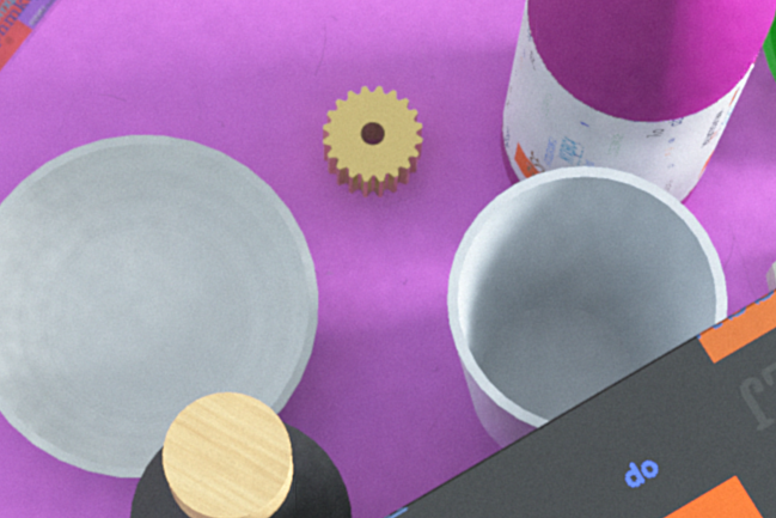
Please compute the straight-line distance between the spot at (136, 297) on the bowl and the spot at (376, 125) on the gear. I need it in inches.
The straight-line distance between the spot at (136, 297) on the bowl and the spot at (376, 125) on the gear is 3.8 in.
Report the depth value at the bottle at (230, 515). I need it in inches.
The bottle at (230, 515) sits 23.6 in from the camera.
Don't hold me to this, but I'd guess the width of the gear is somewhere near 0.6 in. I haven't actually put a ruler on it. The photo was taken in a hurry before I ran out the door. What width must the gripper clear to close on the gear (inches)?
The true width of the gear is 1.3 in.
